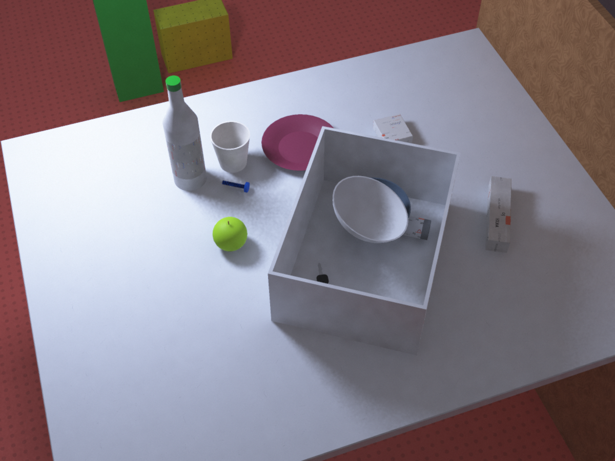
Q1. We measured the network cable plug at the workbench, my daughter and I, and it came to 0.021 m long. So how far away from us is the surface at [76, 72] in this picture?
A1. ~3.39 m.

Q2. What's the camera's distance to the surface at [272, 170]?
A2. ~1.9 m.

